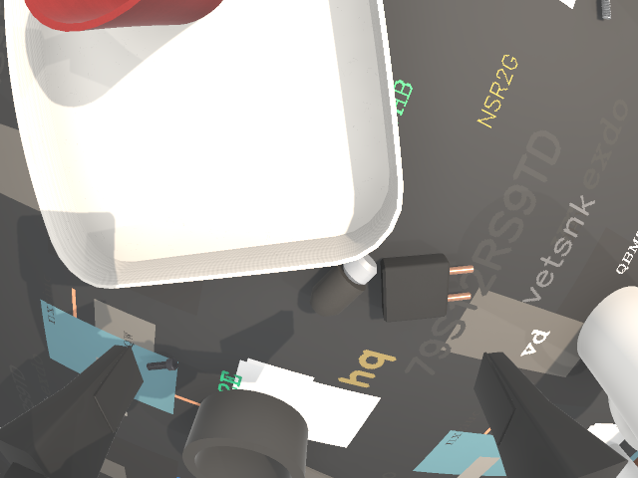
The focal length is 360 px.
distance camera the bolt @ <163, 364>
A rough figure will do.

25 centimetres

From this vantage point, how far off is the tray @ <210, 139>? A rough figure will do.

19 centimetres

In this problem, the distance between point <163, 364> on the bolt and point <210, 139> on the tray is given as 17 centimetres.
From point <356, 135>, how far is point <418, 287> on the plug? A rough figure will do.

9 centimetres

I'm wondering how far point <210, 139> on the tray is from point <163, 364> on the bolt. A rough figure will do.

17 centimetres

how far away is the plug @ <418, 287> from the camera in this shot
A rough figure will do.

20 centimetres

